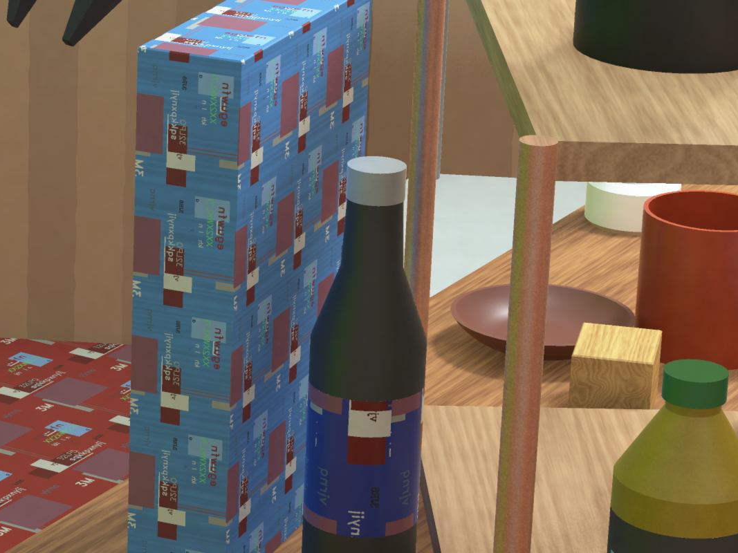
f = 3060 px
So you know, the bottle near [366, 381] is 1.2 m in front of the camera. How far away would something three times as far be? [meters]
3.6 metres
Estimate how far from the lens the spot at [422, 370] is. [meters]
1.21 metres
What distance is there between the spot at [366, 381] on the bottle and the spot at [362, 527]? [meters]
0.06 metres
